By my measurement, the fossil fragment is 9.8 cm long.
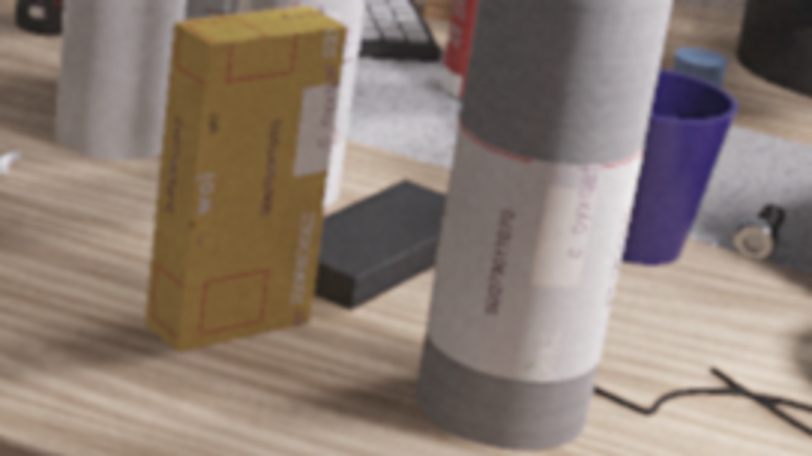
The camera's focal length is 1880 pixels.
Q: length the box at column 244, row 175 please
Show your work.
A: Distance from the camera ~ 98.5 cm
Edge pixels: (230, 339), (261, 13)
Apparent size = sqrt((261 - 230)**2 + (339 - 13)**2) = 327 px
True size = distance from the camera * apparent size / focal length = 98.5 * 327 / 1880 = 17.1 cm
